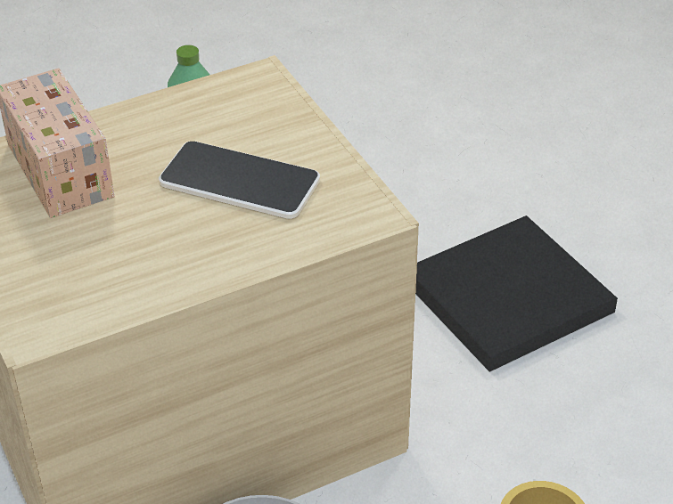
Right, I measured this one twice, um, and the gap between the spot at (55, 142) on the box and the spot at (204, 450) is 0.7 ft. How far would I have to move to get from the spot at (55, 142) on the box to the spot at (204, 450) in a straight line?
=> 0.7 ft
